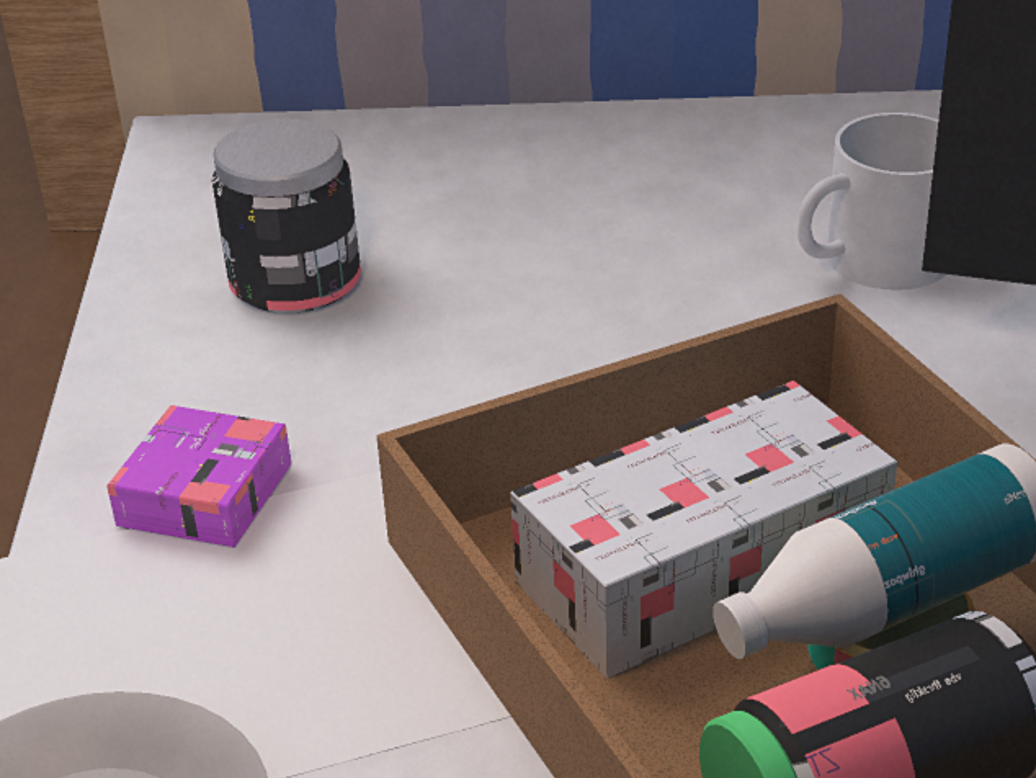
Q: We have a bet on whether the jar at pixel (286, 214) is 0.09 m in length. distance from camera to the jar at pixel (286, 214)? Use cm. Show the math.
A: Real size ~ 12.5 cm
Edges: (274, 120), (296, 312)
Apparent size = sqrt((296 - 274)**2 + (312 - 120)**2) = 193 px
Focal length ~ 1900 px
Depth = focal length * real size / apparent size = 1900 * 12.5 / 193 = 123.1 cm
